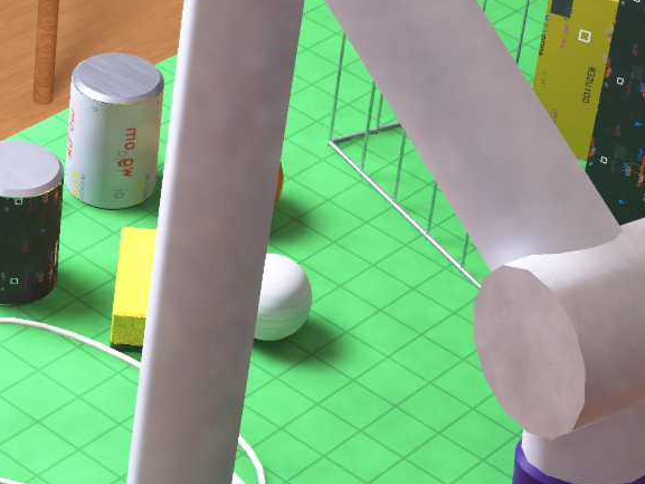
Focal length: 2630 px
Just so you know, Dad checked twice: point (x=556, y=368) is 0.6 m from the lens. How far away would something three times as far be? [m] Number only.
1.8
